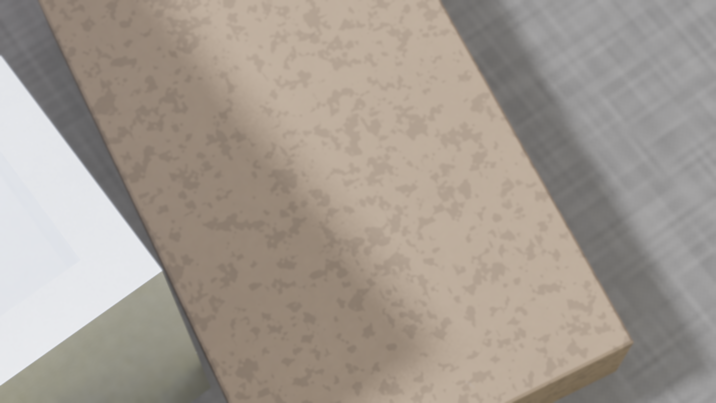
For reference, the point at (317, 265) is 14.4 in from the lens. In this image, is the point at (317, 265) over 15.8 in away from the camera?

No

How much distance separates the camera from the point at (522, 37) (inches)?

The depth is 16.4 in.

